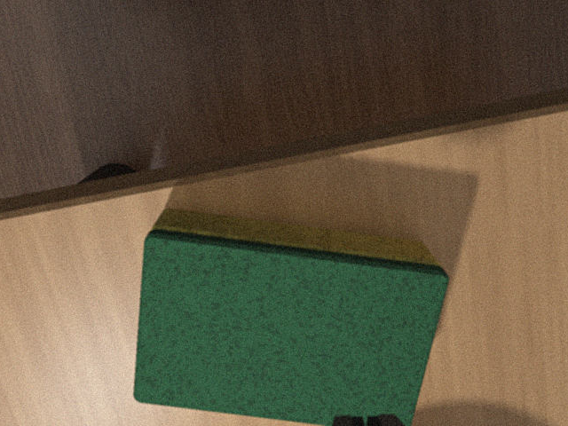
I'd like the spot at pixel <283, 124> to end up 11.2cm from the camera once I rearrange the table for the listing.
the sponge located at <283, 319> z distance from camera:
15.5cm
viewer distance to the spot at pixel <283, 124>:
79.4cm
